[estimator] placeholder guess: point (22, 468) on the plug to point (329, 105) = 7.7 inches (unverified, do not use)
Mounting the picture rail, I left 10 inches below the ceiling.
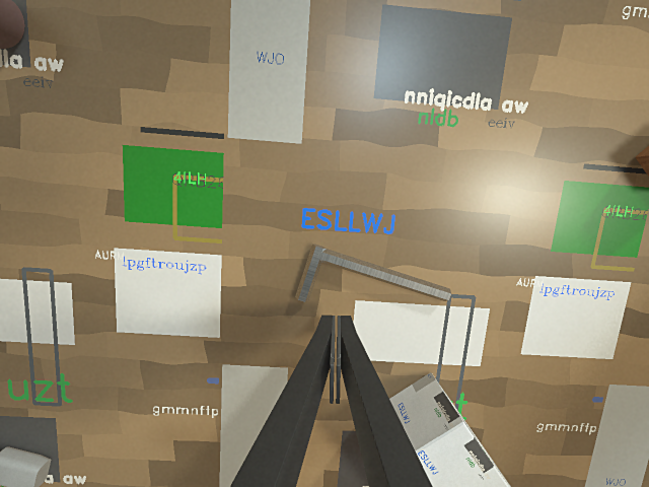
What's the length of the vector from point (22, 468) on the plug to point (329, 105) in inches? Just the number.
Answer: 10.4
